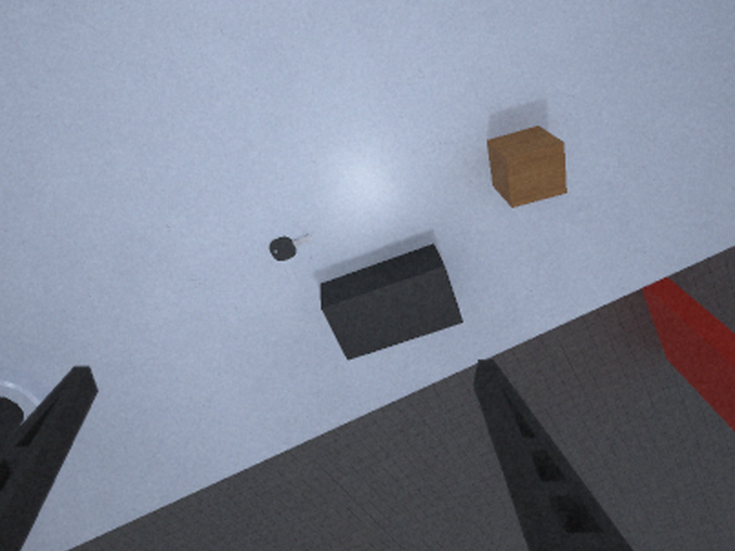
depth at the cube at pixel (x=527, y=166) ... 15 in.
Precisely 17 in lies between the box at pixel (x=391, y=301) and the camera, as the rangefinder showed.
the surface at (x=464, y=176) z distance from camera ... 16 in.
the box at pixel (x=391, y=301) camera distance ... 17 in.
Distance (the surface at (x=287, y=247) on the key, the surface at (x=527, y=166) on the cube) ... 8 in.
